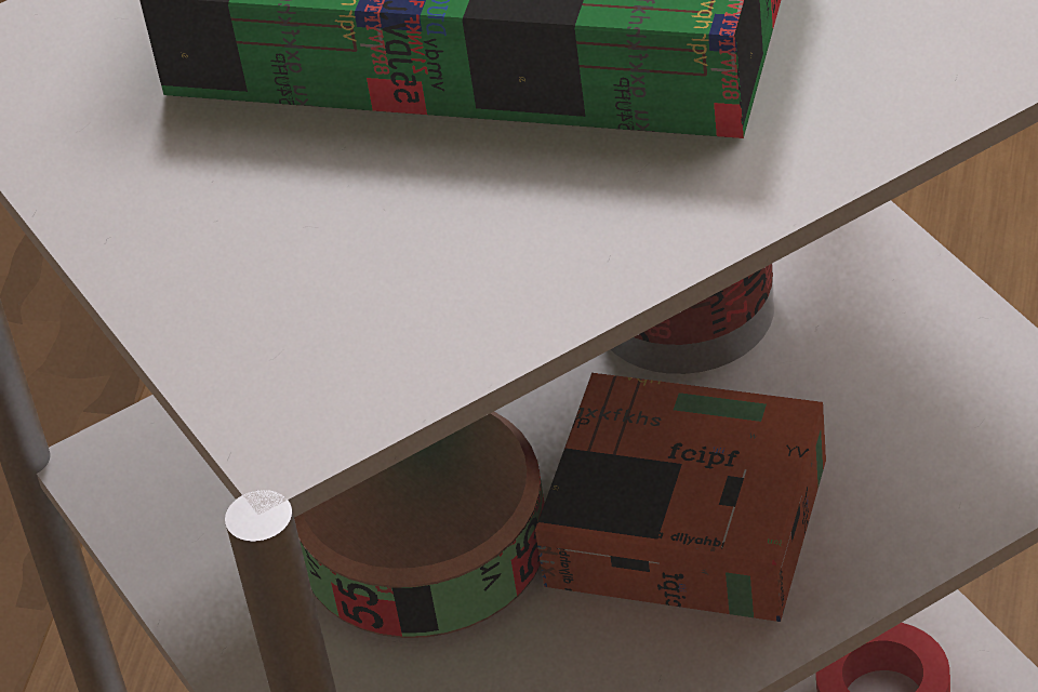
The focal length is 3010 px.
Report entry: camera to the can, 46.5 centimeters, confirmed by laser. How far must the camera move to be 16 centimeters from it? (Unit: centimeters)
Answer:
30.5
